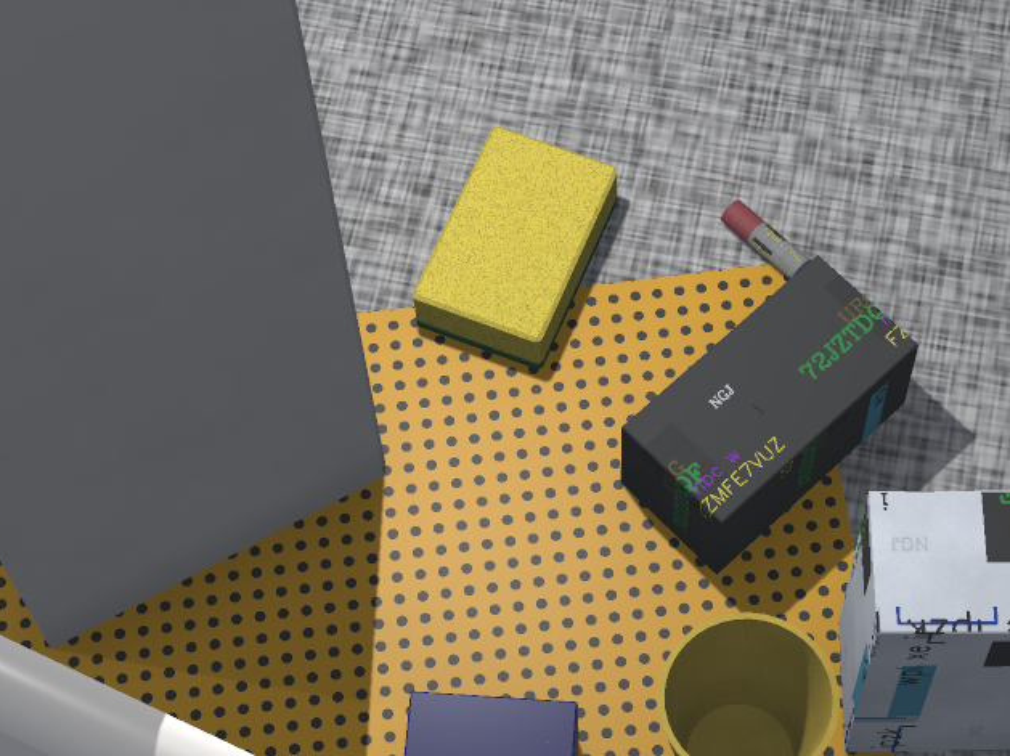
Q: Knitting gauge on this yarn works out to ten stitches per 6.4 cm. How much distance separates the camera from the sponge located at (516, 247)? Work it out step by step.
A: Actual size ~ 11.0 cm
Endpoints: (471, 344), (559, 148)
Apparent size = sqrt((559 - 471)**2 + (344 - 148)**2) = 215 px
Focal length ~ 2630 px
Depth = focal length * actual size / apparent size = 2630 * 11.0 / 215 = 134.6 cm
